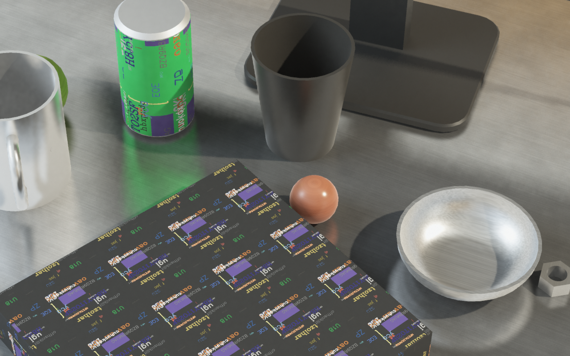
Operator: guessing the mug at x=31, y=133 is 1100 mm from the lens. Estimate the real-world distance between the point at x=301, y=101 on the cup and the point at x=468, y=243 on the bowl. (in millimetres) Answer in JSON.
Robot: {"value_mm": 185}
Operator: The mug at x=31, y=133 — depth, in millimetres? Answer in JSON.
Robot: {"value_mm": 1154}
